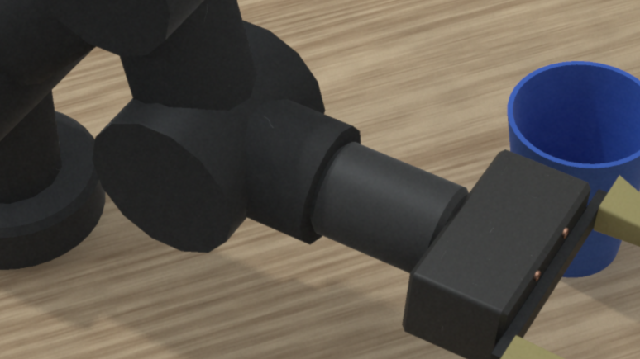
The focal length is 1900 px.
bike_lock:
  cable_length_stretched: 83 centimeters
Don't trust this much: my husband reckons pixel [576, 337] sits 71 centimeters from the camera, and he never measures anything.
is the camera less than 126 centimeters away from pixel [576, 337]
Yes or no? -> yes
